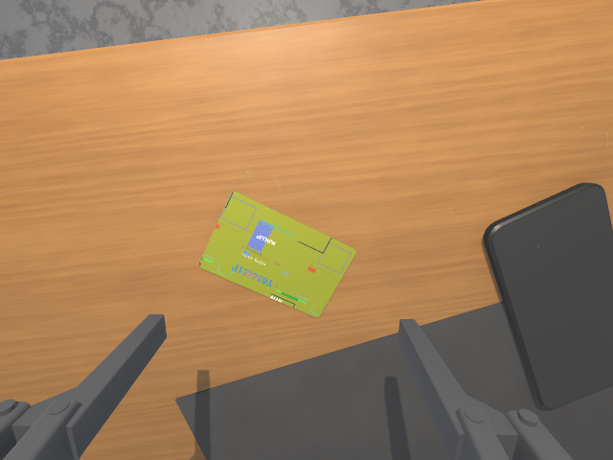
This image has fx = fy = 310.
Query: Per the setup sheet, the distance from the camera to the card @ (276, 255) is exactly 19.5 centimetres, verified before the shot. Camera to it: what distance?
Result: 19.5 centimetres
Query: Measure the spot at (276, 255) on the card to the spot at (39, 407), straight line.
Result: 12.6 centimetres
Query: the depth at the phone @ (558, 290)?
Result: 20.2 centimetres
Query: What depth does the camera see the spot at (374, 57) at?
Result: 16.9 centimetres
